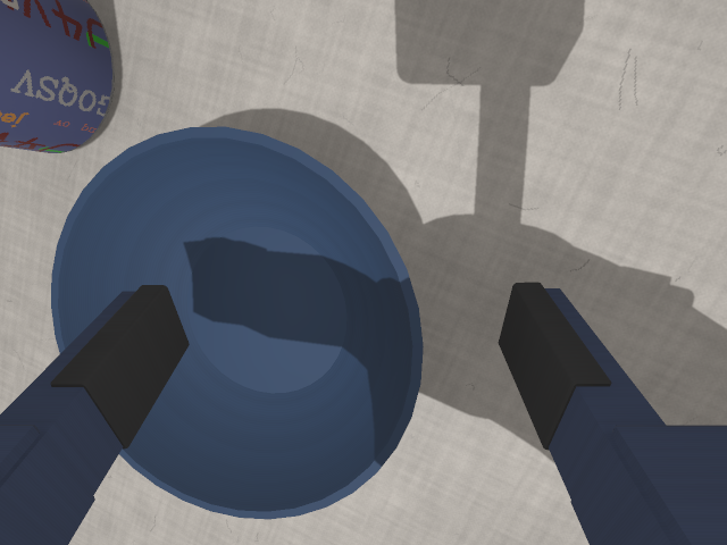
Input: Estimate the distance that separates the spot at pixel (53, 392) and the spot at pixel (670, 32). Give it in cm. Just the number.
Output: 18.9
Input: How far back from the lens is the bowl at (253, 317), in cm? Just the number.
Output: 14.6
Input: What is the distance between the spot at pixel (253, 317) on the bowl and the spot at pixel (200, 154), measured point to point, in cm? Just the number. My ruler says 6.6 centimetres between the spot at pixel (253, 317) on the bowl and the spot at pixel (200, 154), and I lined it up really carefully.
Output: 6.6
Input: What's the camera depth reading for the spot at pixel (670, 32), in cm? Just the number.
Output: 10.7
